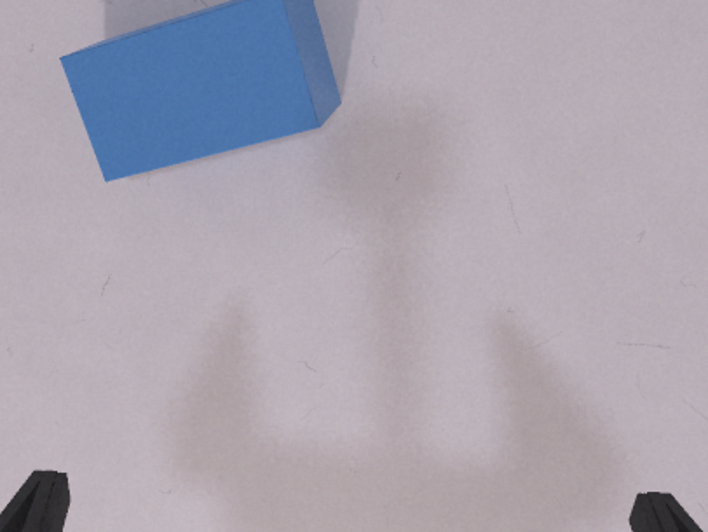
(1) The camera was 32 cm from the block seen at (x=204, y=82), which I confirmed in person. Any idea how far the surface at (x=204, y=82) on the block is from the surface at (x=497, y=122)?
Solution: 10.2 cm.
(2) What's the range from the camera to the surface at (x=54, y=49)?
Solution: 36.5 cm.
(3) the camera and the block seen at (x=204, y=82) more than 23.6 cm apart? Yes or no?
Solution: Yes.
